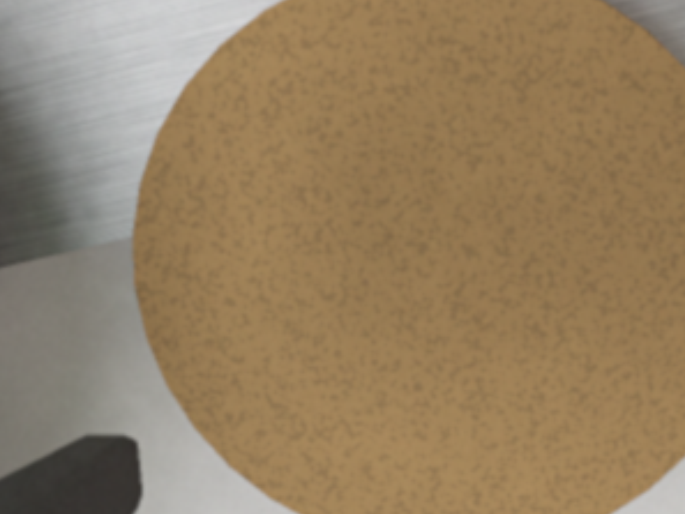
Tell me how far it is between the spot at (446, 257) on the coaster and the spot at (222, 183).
3.2 cm.
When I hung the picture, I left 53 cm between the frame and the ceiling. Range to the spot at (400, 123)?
16 cm.
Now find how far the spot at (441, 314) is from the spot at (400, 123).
2.8 cm.
